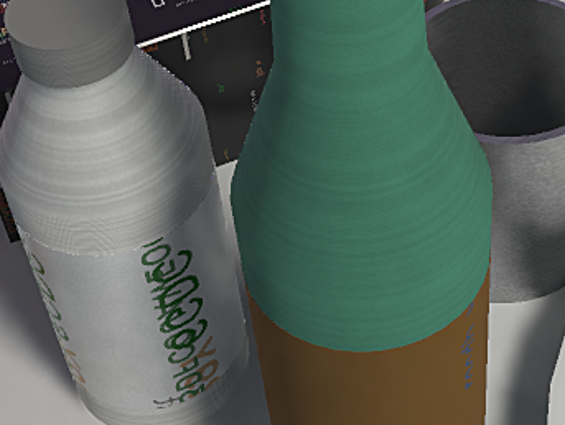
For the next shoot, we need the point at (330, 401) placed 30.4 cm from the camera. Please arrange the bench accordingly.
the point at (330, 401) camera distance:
31.8 cm
